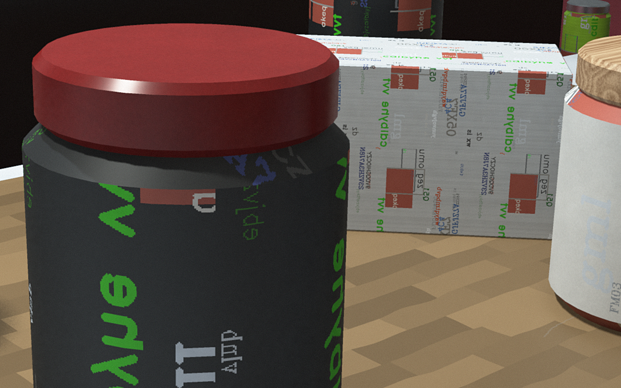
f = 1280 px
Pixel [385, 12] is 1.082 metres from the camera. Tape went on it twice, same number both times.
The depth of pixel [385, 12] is 1.082 metres.
